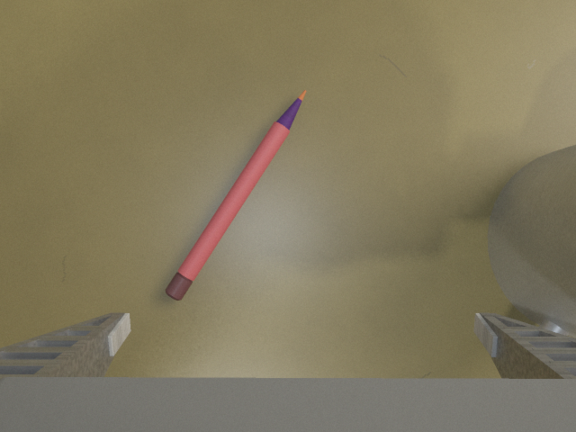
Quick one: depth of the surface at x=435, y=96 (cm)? 23.8 cm.
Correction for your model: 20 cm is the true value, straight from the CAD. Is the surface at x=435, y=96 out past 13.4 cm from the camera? Yep.
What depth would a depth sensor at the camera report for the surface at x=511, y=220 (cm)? 18 cm.
